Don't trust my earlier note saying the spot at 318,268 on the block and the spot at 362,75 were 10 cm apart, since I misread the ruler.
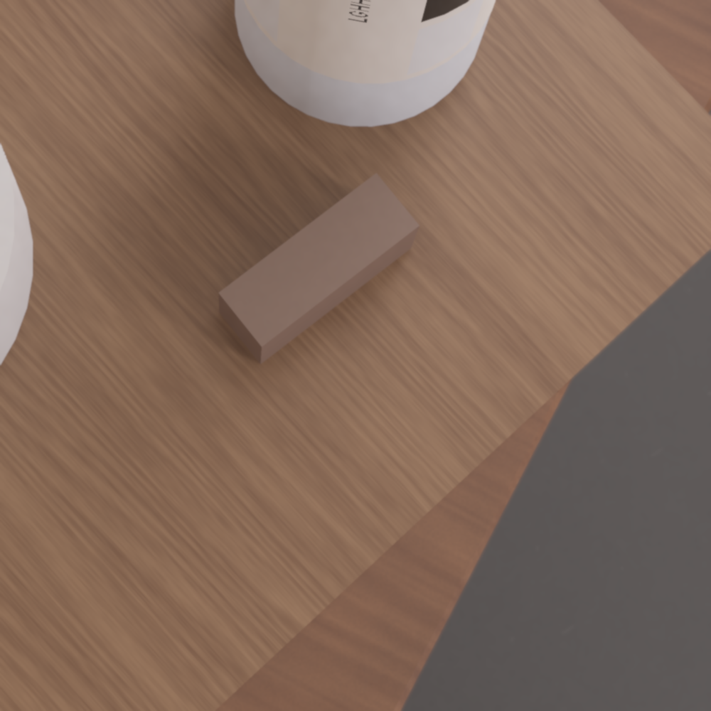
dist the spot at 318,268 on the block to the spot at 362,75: 5 cm
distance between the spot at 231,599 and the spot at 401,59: 16 cm
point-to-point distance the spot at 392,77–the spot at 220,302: 8 cm
